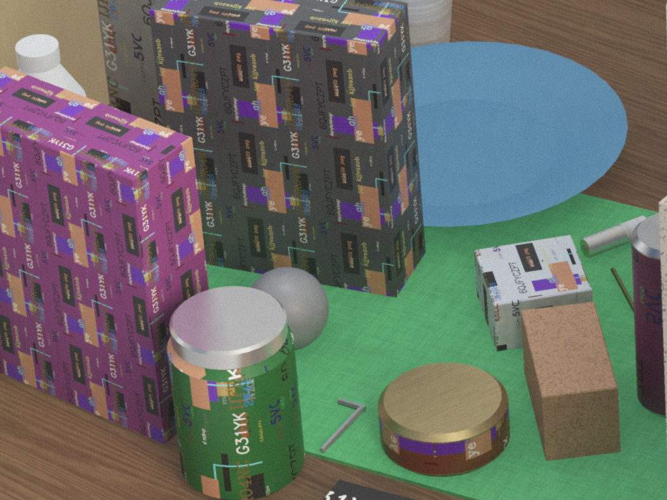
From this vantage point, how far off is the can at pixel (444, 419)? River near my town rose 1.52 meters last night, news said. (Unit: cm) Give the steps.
True span ≈ 8.5 cm
Edge pixels: (378, 423), (509, 415)
Span in the image = sqrt((509 - 378)^2 + (423 - 415)^2) = 131 px
Focal length ≈ 4090 px
Depth = focal length * true span / span in the image = 4090 * 8.5 / 131 = 265.4 cm
